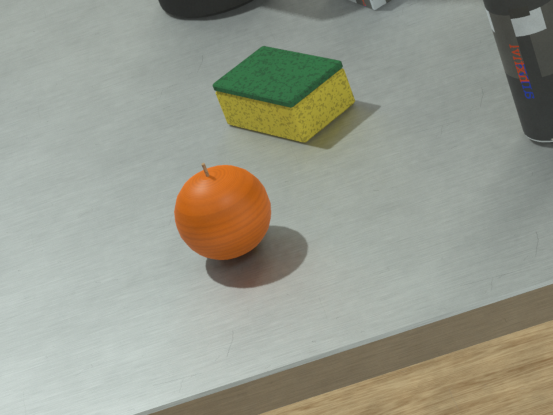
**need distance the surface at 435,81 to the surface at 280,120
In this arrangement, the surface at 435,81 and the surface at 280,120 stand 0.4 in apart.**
0.4 in can't be right. It looks like about 0.4 feet.

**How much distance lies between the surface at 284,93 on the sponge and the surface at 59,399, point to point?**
Approx. 1 foot

